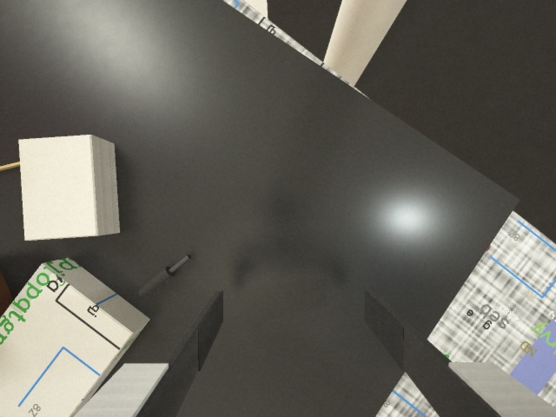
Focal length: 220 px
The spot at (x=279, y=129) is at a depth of 16.8 cm.
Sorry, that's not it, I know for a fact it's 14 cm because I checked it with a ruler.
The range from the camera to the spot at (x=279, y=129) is 14 cm.
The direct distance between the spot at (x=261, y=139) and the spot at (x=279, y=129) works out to 1.3 cm.
